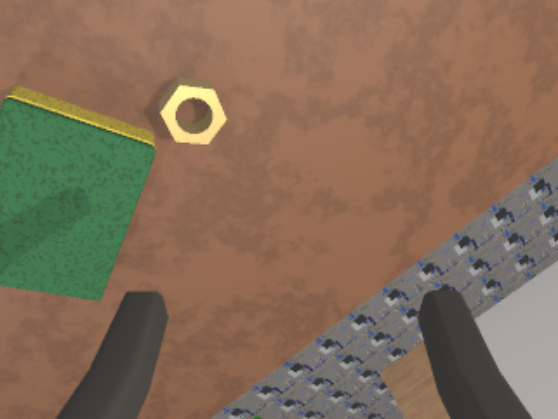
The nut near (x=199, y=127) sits 10.5 inches from the camera.
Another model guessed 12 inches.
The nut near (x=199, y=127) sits 10.5 inches from the camera.
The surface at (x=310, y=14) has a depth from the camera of 10.3 inches.
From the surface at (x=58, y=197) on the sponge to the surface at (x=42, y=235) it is 1.1 inches.
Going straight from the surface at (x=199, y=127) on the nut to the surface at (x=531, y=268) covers 82.9 inches.
